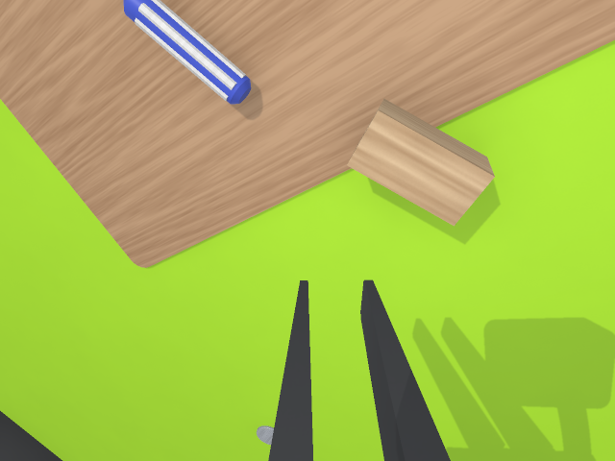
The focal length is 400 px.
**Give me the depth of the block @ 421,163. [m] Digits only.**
0.177

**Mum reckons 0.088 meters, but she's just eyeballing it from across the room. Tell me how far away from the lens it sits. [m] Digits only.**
0.177

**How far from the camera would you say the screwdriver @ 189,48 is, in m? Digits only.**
0.19

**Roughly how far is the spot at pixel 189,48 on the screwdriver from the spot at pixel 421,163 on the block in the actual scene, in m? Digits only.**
0.121

